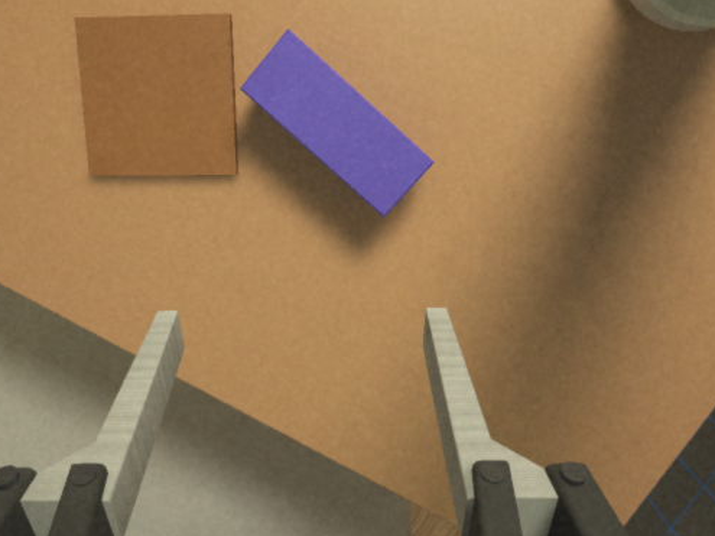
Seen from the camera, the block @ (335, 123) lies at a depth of 12.1 inches.
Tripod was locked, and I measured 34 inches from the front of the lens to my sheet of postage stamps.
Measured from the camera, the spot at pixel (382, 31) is 13.3 inches away.
